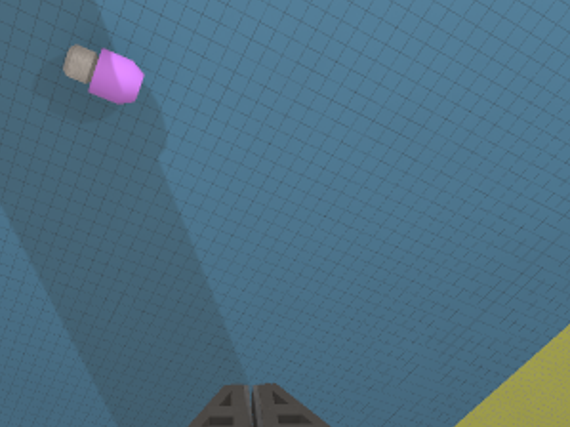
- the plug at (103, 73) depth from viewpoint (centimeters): 26.4
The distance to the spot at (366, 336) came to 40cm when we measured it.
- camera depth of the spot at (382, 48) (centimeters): 29.8
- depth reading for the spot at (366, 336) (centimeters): 40
